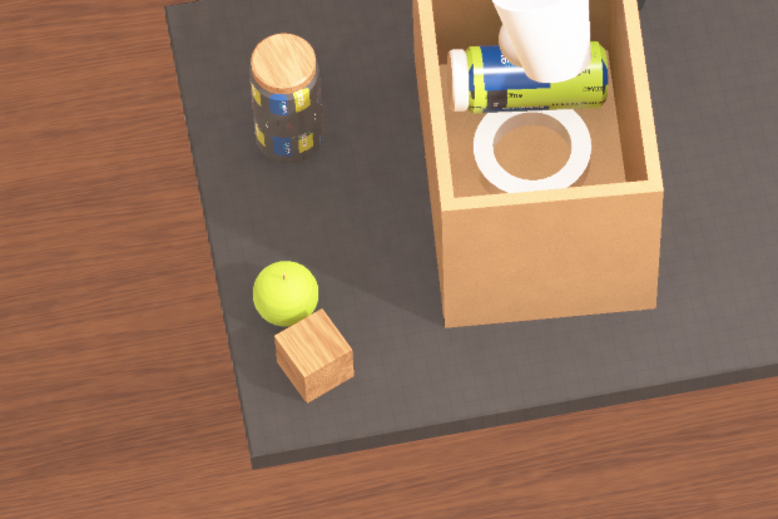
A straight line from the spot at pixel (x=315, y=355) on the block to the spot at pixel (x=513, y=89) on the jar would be 0.33 metres long.
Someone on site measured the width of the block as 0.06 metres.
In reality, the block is 0.06 metres wide.
